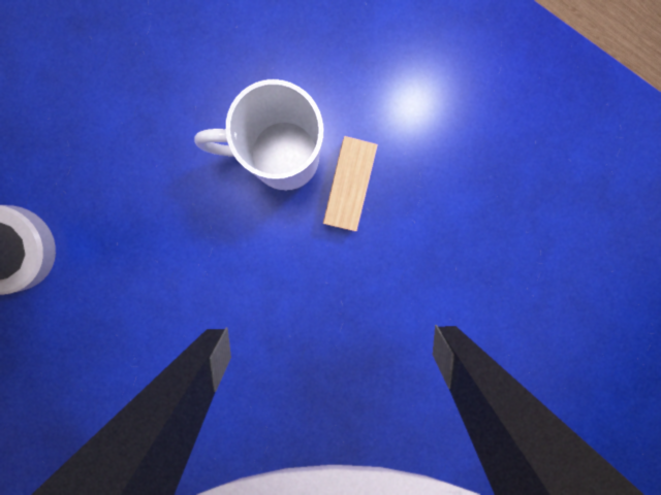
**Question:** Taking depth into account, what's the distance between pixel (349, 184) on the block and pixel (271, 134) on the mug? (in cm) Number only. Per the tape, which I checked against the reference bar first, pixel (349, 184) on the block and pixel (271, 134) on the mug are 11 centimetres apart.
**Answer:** 11

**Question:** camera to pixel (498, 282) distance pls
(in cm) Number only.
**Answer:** 43.6

